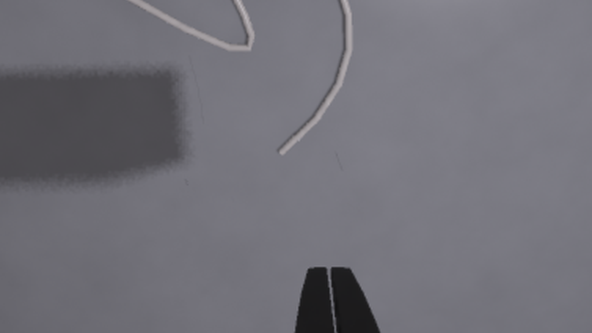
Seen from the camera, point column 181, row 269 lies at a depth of 387 millimeters.
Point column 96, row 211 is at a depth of 360 millimeters.
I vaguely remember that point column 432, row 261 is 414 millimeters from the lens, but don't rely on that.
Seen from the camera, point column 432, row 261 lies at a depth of 392 millimeters.
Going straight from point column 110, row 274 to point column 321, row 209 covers 165 millimeters.
